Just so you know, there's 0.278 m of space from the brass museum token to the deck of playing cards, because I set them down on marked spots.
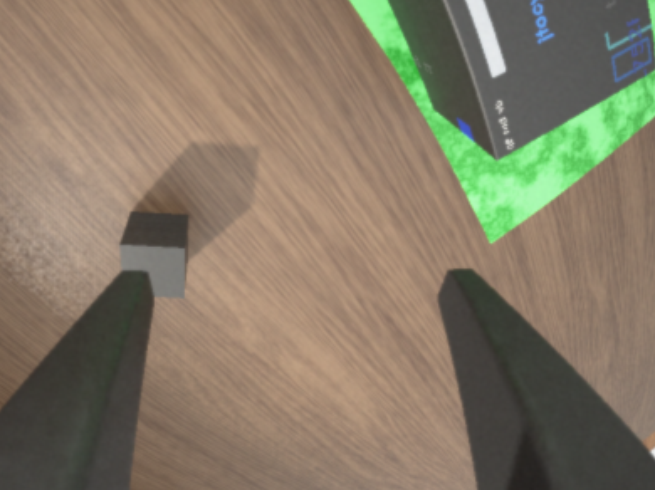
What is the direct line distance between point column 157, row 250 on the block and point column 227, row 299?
The distance is about 0.082 m.
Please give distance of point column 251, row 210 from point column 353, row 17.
approx 0.123 m
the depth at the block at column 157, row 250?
I'd estimate 0.222 m.
